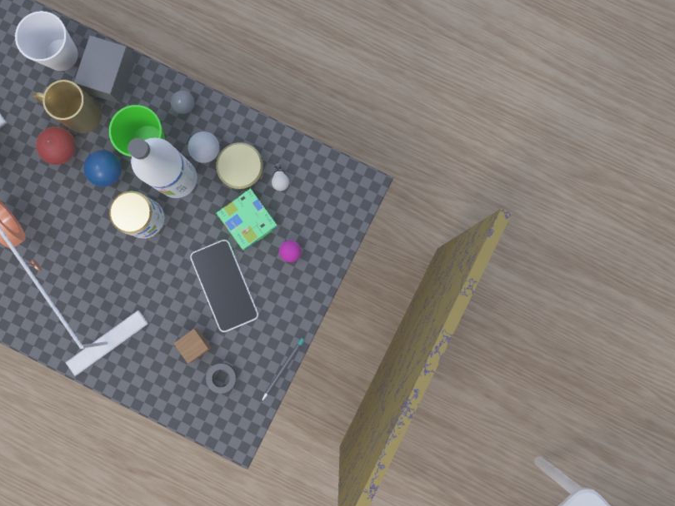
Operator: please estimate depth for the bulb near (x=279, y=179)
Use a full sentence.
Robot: The distance between the lens and the bulb near (x=279, y=179) is 1.57 m.
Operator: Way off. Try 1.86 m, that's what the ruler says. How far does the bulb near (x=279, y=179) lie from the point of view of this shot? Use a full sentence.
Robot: The distance between the lens and the bulb near (x=279, y=179) is 1.86 m.
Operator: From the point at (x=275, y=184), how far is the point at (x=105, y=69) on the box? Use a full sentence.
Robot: The distance from the point at (x=105, y=69) on the box to the point at (x=275, y=184) is 0.43 m.
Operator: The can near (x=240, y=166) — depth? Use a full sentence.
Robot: Along the camera's viewing axis, the can near (x=240, y=166) is 1.86 m out.
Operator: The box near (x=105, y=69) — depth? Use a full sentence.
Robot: The distance from the camera to the box near (x=105, y=69) is 1.82 m.
